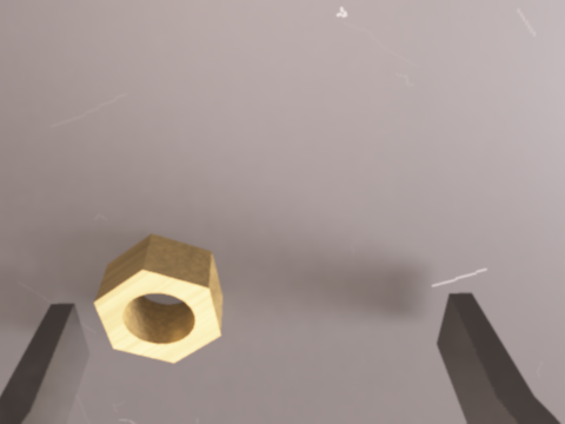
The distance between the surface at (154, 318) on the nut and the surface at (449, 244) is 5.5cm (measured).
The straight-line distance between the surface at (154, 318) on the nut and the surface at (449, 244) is 5.5cm.
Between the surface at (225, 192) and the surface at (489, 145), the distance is 4.3cm.
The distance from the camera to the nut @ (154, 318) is 9.4cm.
